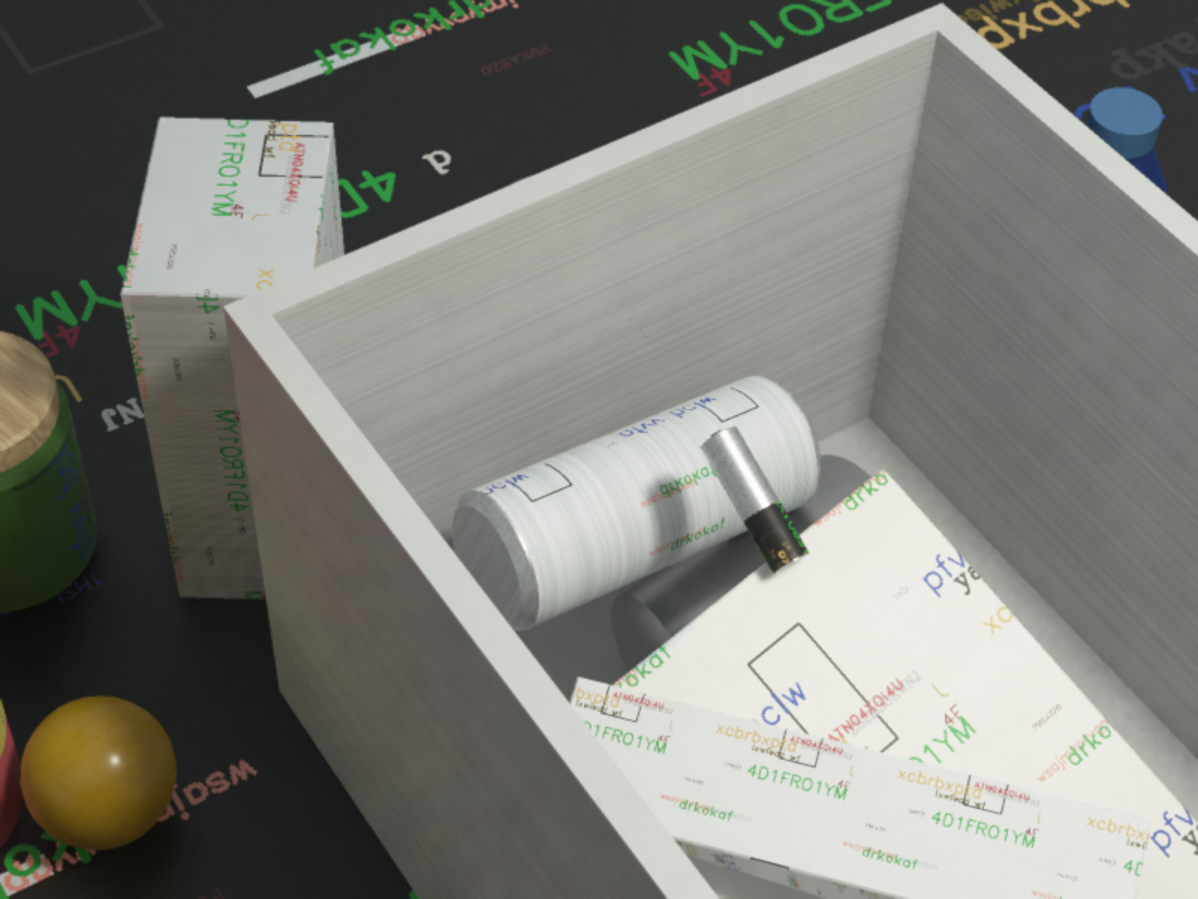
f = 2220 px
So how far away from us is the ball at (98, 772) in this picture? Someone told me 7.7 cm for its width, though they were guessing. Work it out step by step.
True size ≈ 5.5 cm
Opposite edges: (21, 772), (175, 772)
Size in pixels = 175 − 21 = 154 px
Distance = focal length × true size ÷ size in pixels = 2220 × 5.5 ÷ 154 = 79.3 cm
